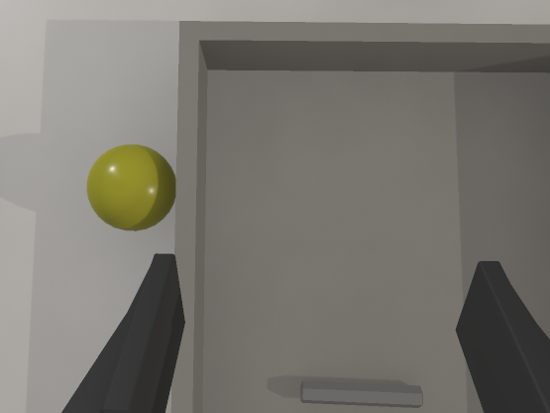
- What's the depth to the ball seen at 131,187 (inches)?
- 7 in
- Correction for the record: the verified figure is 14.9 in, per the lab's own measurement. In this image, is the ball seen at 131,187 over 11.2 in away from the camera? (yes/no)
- yes
